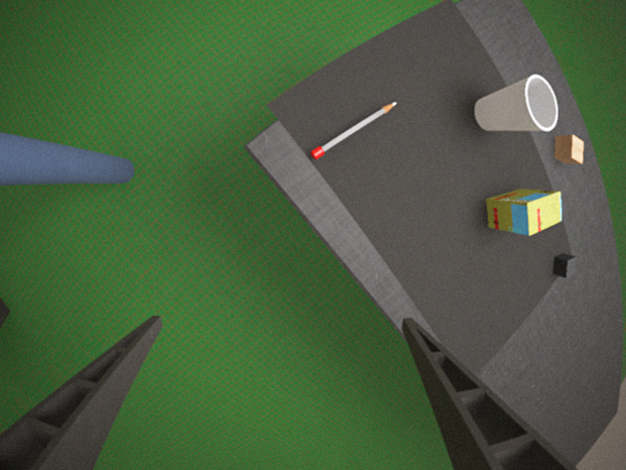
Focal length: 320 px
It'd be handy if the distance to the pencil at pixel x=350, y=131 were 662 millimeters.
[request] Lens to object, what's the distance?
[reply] Estimated at 341 millimeters.
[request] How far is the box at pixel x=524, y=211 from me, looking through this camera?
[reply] I'd say 339 millimeters.
